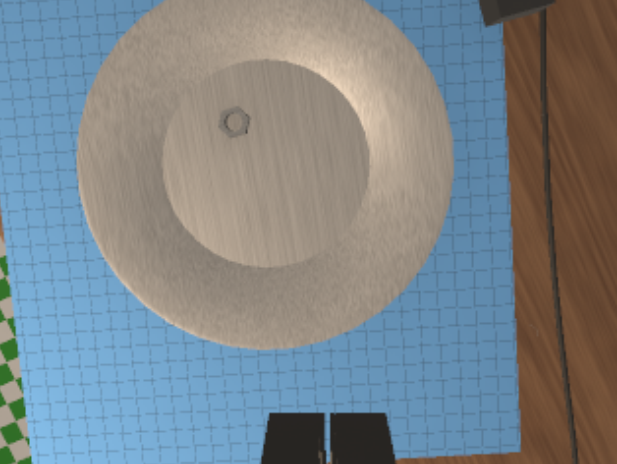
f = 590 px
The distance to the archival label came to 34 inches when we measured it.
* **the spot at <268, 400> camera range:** 14.7 inches.
